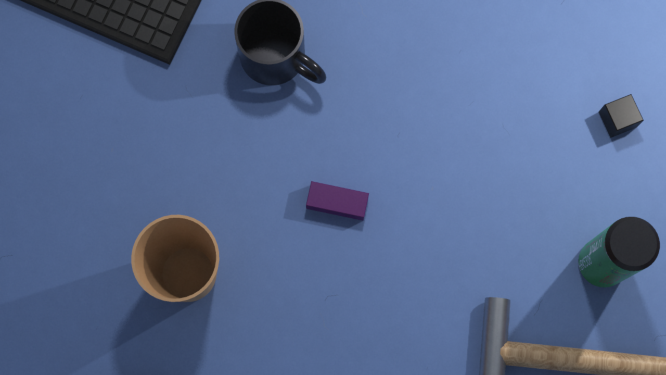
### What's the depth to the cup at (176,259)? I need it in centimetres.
128.9 centimeters

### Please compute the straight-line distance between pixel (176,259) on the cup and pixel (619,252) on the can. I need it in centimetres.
45.9 centimeters

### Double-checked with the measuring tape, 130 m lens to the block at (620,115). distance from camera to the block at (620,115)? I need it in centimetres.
130 m can't be right. It looks like about 129.5 centimeters.

